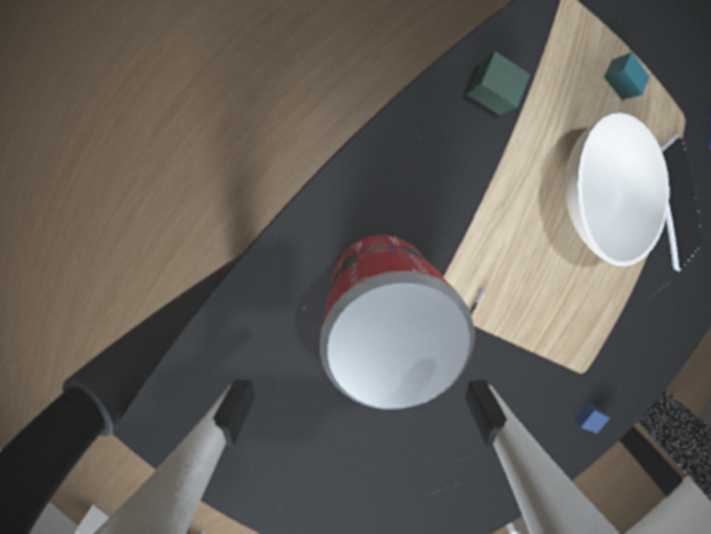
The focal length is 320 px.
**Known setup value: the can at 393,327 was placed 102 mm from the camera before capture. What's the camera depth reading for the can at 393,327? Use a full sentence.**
The distance from the camera to the can at 393,327 is 102 mm.

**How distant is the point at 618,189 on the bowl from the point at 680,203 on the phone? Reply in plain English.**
Straight-line distance, the point at 680,203 on the phone to the point at 618,189 on the bowl: 91 mm.

